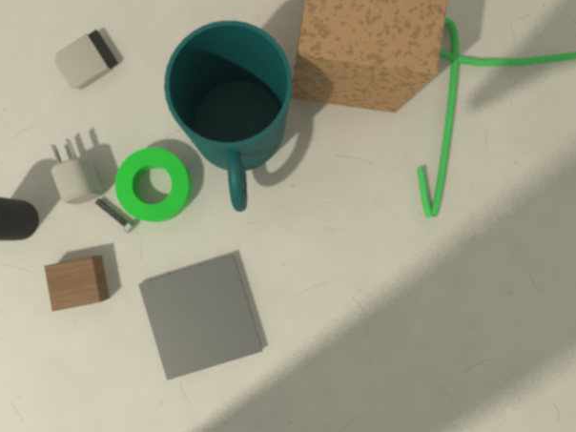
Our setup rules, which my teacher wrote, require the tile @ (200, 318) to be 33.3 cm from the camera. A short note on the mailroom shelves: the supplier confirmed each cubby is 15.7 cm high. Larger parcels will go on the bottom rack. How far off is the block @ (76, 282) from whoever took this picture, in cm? 34
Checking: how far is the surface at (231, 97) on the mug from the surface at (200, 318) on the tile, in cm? 18.3
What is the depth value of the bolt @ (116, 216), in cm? 35.9
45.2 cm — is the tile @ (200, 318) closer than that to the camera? Yes
